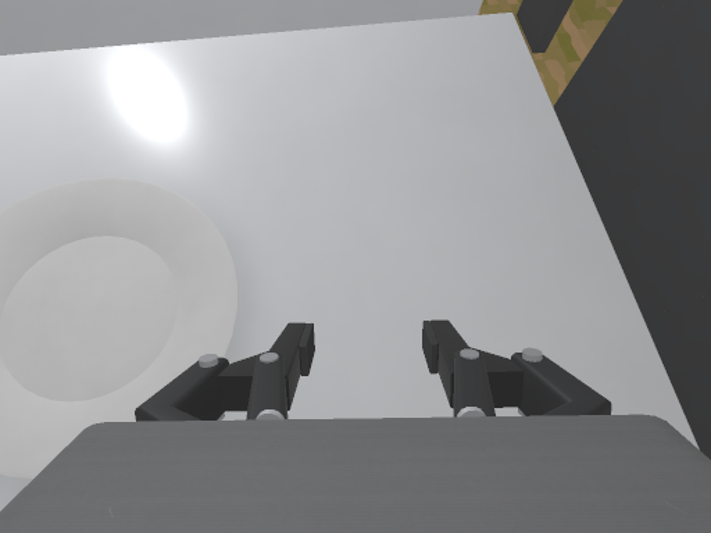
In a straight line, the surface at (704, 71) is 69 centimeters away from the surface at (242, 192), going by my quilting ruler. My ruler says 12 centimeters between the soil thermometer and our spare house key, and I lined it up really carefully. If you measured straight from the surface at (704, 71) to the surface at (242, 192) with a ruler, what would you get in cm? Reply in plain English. According to the information above, 69 centimeters.
